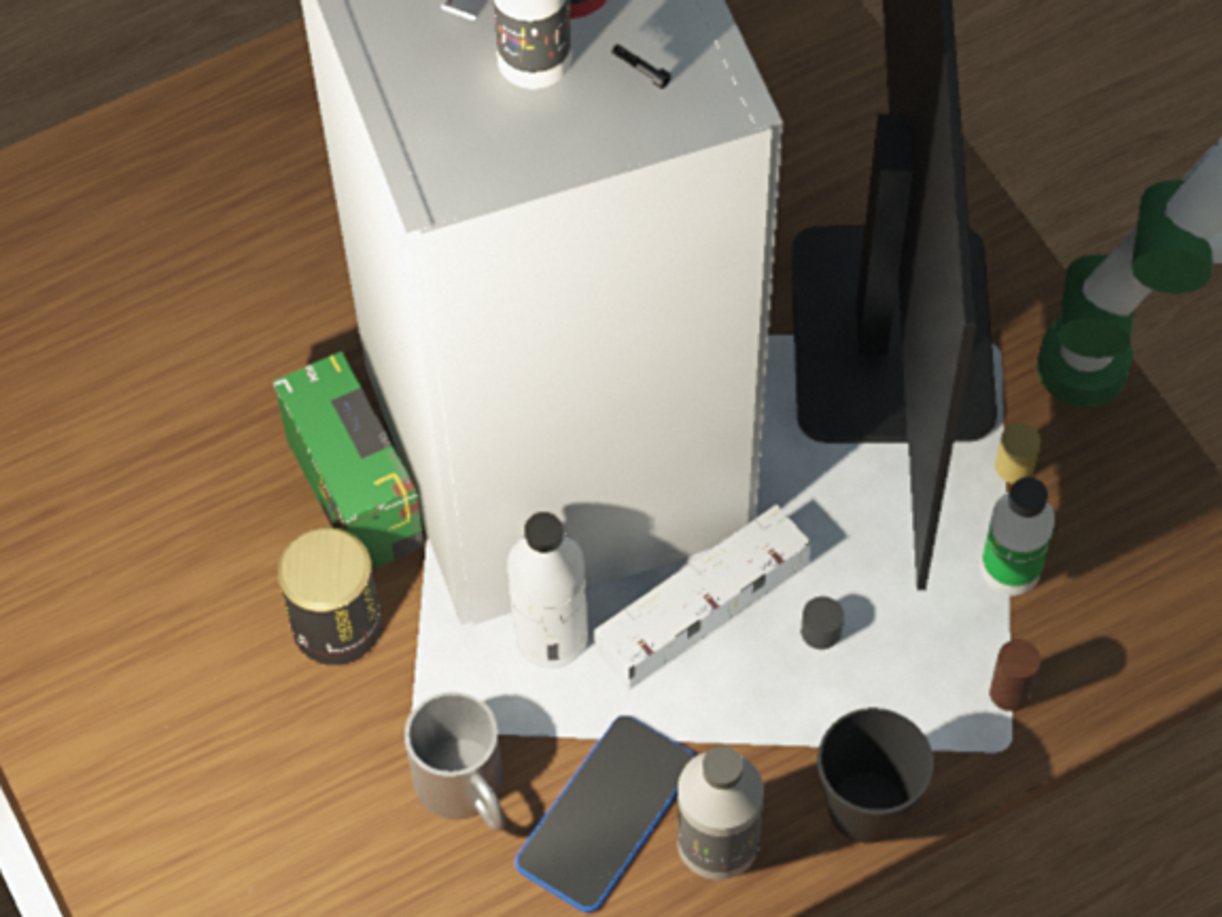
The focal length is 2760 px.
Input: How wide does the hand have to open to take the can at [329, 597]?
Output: 0.07m.
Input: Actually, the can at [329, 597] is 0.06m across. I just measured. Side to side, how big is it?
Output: 0.06m.
